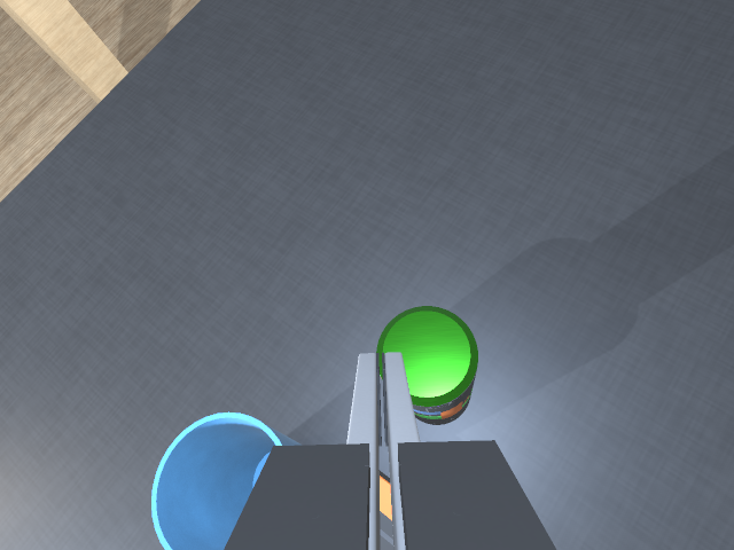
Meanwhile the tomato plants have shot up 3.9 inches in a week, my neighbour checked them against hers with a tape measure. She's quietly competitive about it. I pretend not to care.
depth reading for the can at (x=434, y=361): 9.4 inches.
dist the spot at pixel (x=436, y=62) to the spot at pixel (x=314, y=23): 6.1 inches.
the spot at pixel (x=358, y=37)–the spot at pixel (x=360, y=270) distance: 10.9 inches.
